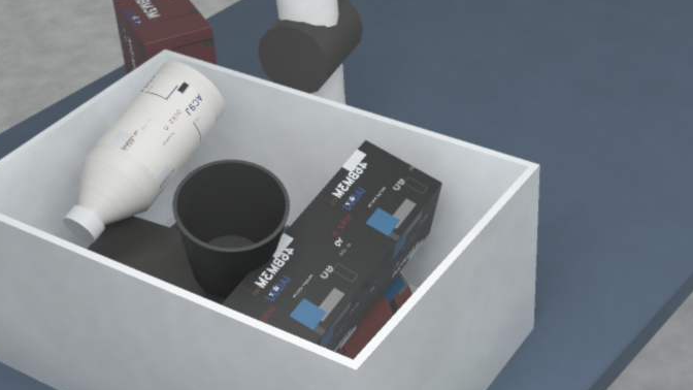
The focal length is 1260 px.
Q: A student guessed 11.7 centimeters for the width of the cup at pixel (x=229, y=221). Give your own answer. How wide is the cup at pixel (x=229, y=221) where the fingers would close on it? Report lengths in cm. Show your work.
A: Distance ≈ 91.2 cm
Opposite edges: (187, 254), (275, 175)
Size in the image = √((275 - 187)² + (254 - 175)²) = 118 px
Real size = distance · size in the image / focal length = 91.2 · 118 / 1260 = 8.5 cm
